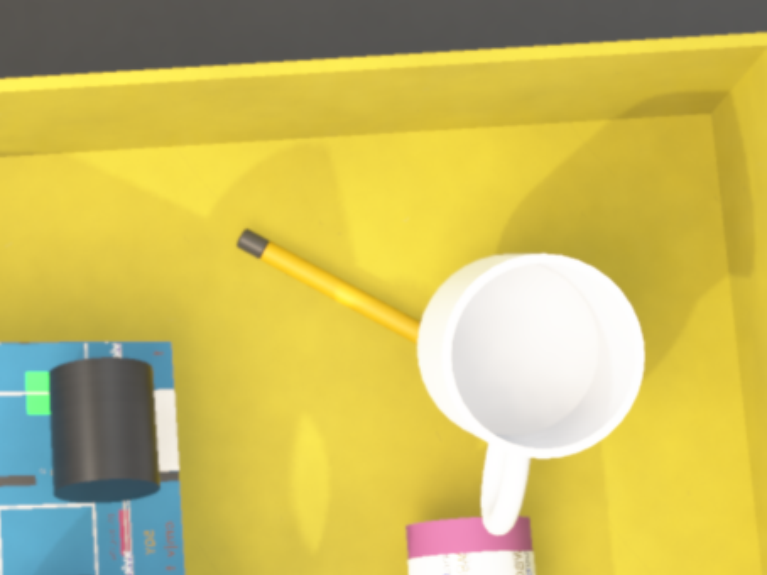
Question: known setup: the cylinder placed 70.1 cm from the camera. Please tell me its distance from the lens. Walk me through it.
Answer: Depth = 70.1 cm (given)
No estimate is needed, so the answer is 70.1 cm.
